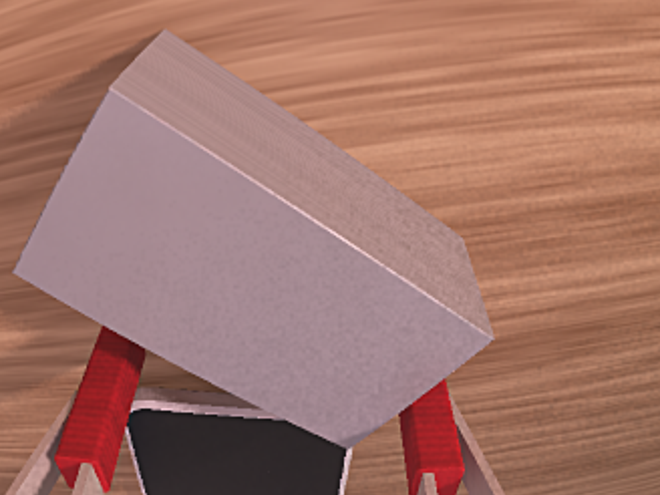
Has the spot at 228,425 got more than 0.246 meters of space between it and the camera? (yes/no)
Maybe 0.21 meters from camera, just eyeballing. no
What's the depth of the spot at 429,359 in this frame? about 0.111 meters
